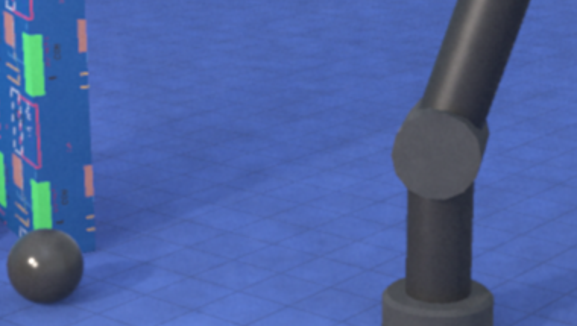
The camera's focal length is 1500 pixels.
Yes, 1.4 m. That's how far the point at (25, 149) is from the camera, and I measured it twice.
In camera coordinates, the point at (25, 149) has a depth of 1.4 m.
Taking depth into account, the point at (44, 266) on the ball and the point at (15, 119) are 0.2 m apart.
